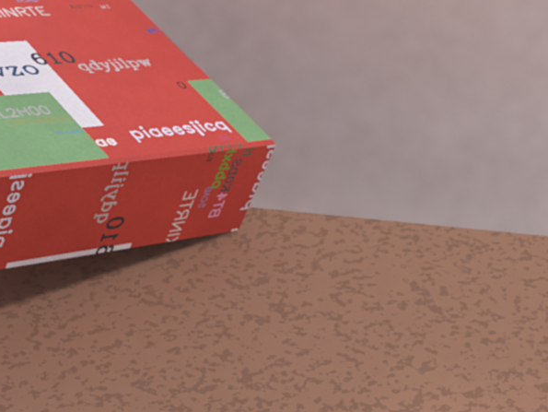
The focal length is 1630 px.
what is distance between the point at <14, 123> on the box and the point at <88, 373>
57 mm

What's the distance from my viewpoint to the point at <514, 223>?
469 mm

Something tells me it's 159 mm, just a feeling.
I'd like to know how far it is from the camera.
469 mm

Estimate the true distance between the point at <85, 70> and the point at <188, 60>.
33 mm

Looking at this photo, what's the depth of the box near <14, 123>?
355 mm

